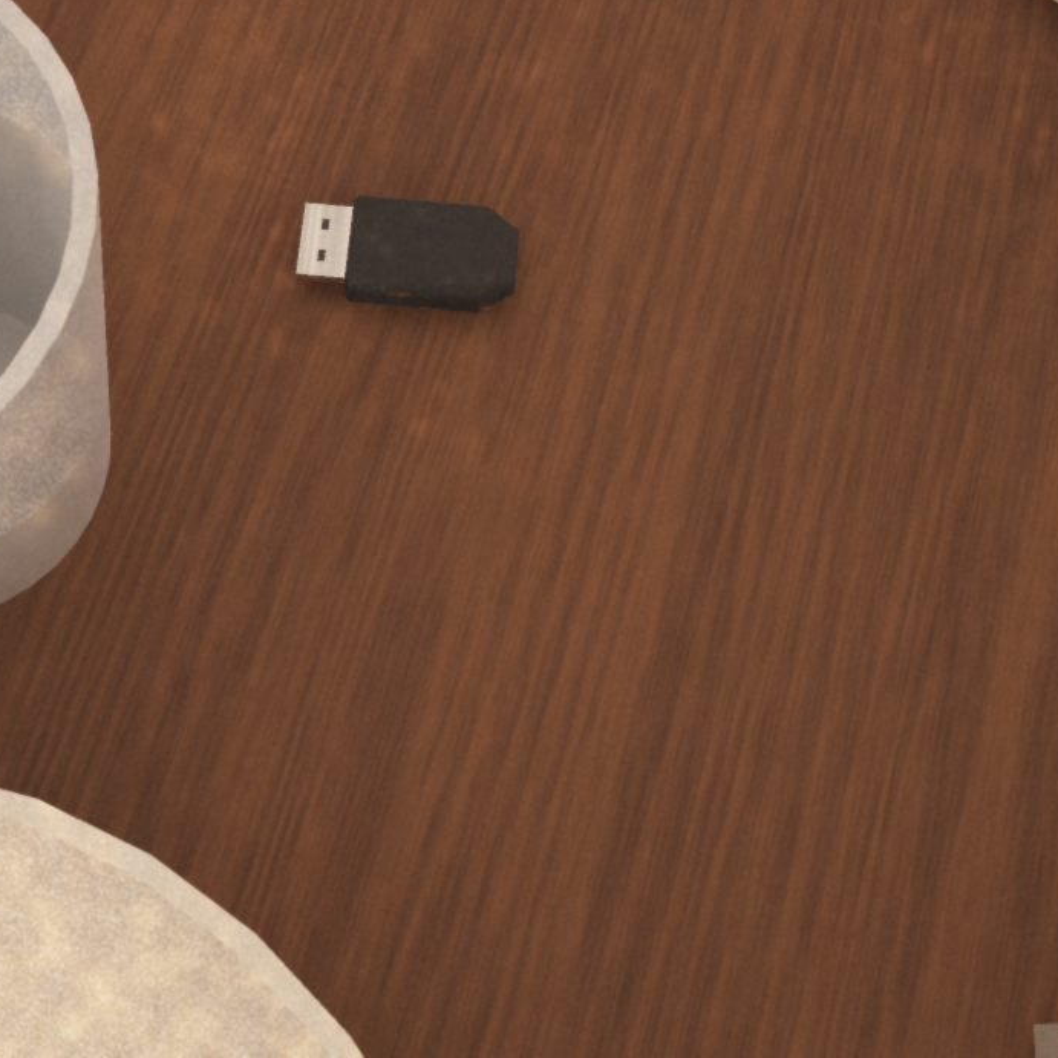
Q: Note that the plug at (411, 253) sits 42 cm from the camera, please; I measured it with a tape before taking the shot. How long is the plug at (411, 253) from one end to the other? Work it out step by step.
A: Depth ≈ 42.0 cm, as given
Edges: (299, 243), (516, 262)
Size in the image = √((516 − 299)² + (262 − 243)²) = 218 px
Focal length ≈ 1710 px
Physical size = depth × size in the image ÷ focal length = 42.0 × 218 ÷ 1710 = 5.4 cm
